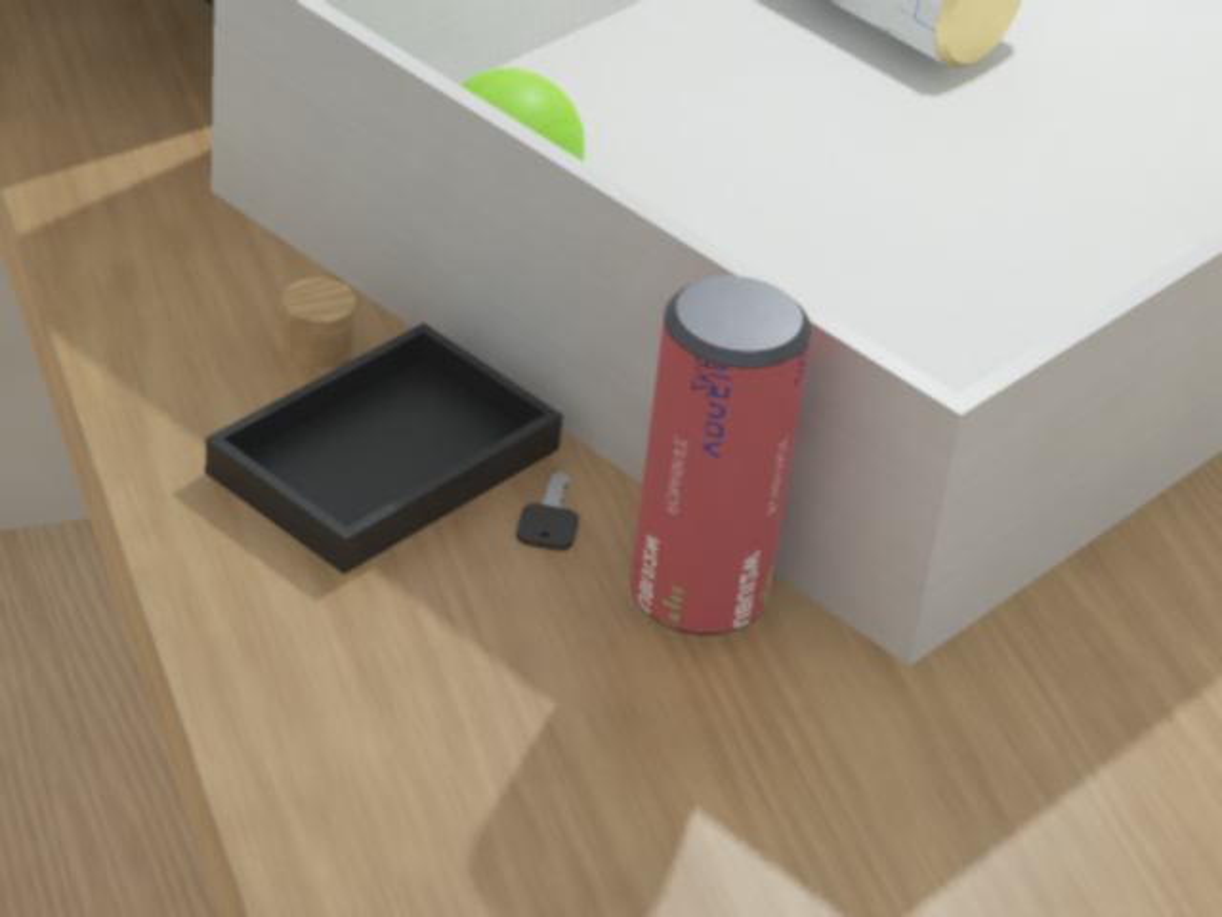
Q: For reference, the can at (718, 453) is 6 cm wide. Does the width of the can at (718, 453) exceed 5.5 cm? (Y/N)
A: Y.
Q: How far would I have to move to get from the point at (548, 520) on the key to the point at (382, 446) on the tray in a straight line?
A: 8.9 cm.
